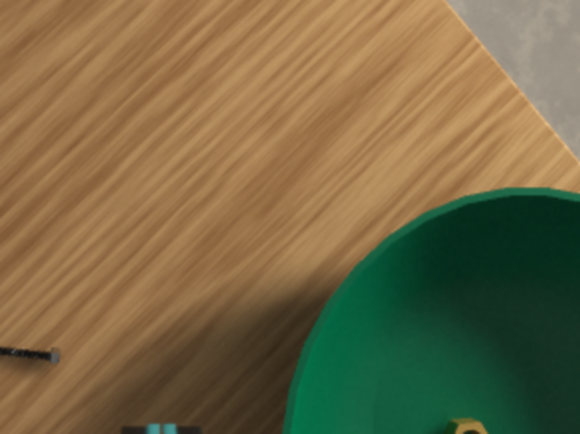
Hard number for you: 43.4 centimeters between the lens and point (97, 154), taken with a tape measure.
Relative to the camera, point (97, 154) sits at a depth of 43.4 centimeters.
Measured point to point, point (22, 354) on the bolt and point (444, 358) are 21.8 centimeters apart.
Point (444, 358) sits 48.8 centimeters from the camera.
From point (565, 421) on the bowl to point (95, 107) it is 29.9 centimeters.
